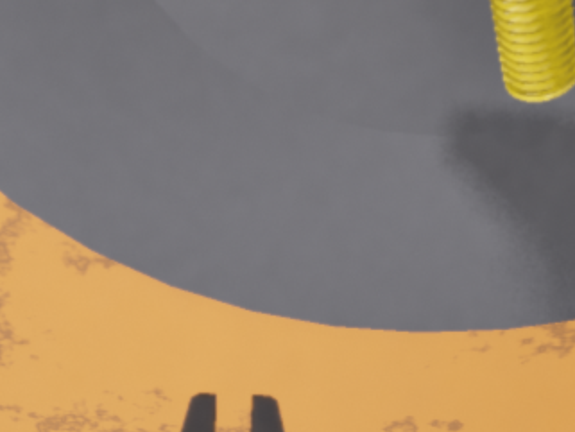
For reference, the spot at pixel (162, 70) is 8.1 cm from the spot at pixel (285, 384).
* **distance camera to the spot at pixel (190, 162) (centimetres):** 13.6
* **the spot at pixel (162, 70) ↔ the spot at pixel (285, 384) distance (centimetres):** 8.1
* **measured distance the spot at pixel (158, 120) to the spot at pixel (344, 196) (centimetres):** 3
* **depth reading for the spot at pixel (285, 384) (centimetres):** 18.8
